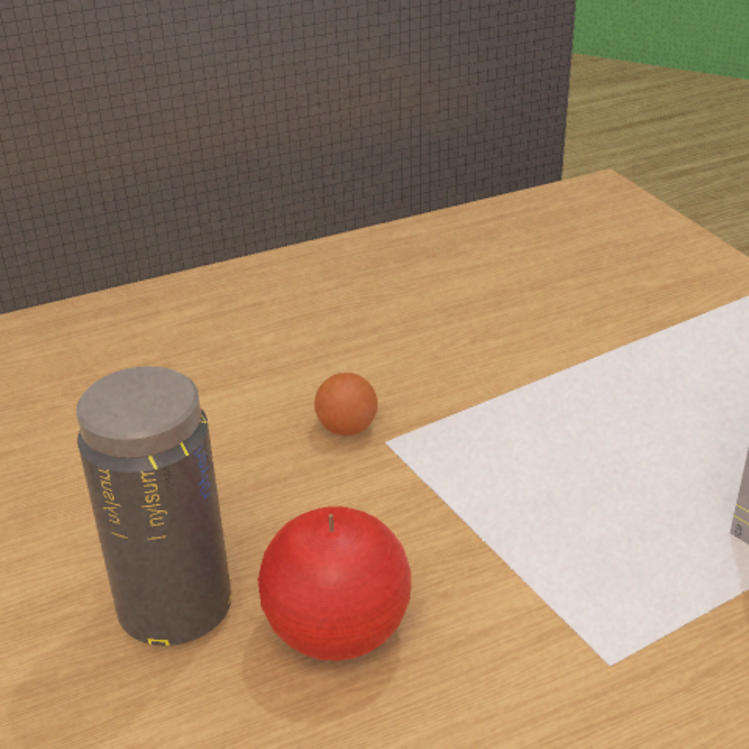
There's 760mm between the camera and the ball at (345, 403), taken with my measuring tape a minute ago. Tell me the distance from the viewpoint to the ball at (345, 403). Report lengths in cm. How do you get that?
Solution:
Distance from the camera = 76.0 cm (from the question)
So the depth is 76.0 cm.
